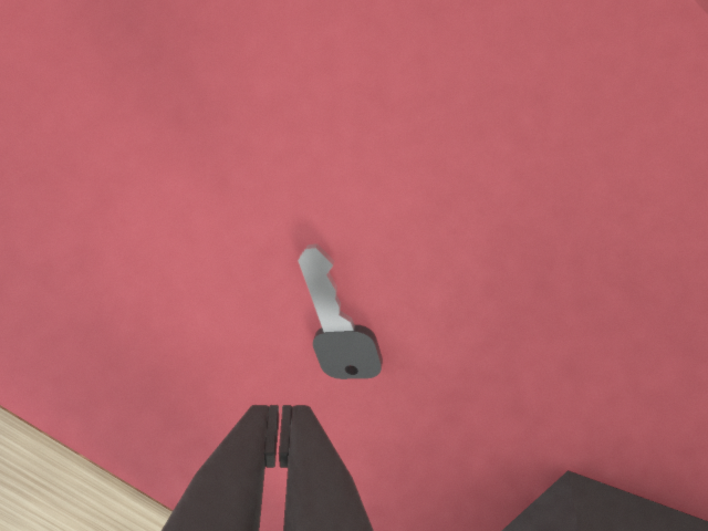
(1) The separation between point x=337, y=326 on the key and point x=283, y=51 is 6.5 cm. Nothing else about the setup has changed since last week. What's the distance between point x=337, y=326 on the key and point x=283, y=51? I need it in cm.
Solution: 6.5
